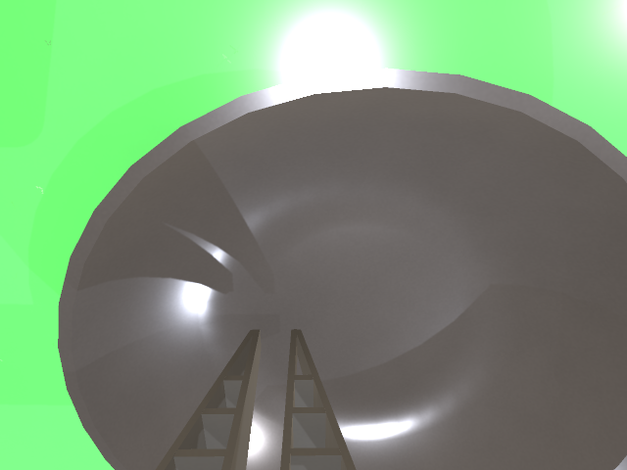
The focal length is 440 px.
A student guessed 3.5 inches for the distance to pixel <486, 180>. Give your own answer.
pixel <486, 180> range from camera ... 4 inches
